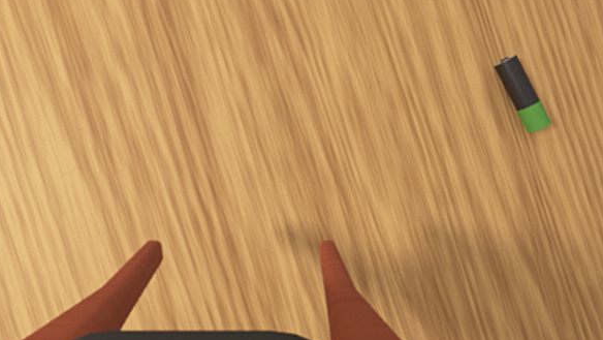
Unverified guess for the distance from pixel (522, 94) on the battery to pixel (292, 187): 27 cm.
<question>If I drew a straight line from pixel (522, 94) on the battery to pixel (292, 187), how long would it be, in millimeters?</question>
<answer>About 159 mm</answer>
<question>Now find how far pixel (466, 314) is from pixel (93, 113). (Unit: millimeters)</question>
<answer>About 250 mm</answer>
